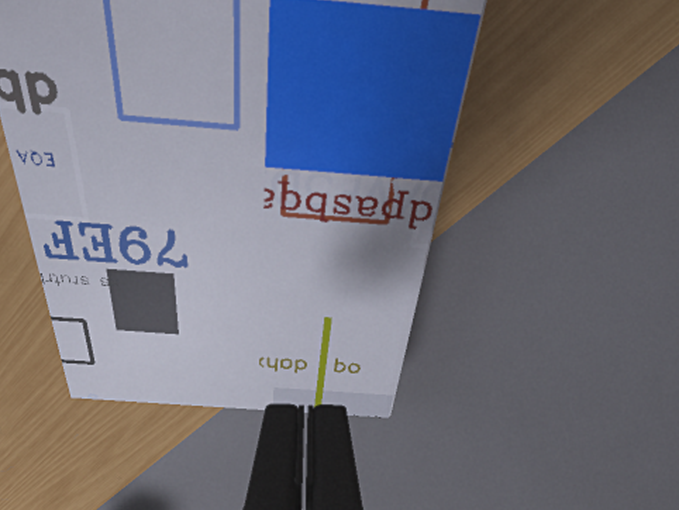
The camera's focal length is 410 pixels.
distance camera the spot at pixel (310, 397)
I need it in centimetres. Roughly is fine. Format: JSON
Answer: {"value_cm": 17}
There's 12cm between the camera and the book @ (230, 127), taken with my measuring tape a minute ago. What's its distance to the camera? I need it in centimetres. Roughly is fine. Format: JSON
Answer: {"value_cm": 12}
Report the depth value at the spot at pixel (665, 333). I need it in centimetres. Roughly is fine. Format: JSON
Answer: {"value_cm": 20}
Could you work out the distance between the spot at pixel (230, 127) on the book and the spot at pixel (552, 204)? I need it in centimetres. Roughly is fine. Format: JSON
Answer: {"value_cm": 12}
